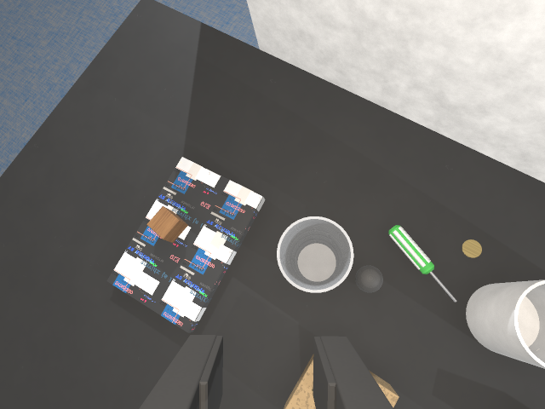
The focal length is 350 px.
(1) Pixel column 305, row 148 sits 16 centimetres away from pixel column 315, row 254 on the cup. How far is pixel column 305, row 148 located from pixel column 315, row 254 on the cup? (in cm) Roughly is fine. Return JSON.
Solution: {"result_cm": 16}
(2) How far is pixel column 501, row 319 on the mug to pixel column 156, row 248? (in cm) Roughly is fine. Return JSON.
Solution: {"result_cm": 43}
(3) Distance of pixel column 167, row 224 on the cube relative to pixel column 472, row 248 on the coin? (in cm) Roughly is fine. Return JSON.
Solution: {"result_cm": 40}
